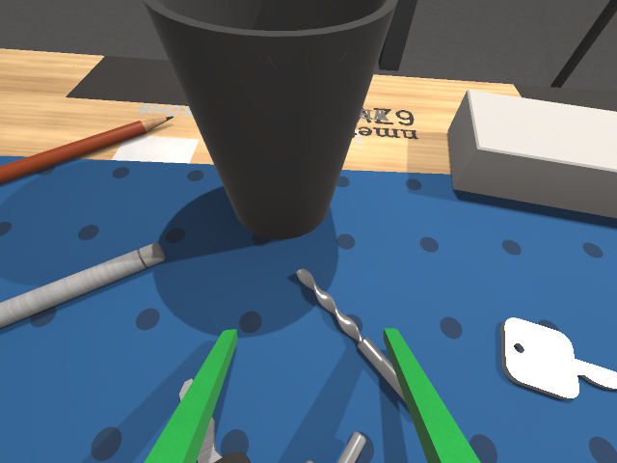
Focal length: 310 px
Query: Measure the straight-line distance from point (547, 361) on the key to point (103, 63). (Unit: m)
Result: 0.35 m
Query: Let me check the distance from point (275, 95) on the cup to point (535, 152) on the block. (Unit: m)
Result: 0.14 m
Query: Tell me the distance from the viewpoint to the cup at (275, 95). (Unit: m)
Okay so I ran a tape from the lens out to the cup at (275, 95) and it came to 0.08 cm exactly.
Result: It looks closer to 0.08 m, so I'd double-check that 0.08 cm.
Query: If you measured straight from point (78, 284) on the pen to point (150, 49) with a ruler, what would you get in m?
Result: 2.56 m
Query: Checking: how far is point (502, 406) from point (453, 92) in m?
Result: 0.23 m
